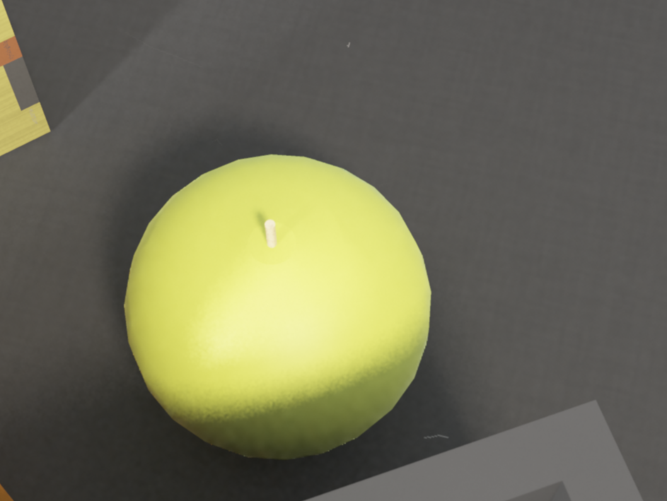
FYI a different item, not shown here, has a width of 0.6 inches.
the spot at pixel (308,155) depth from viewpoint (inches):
17
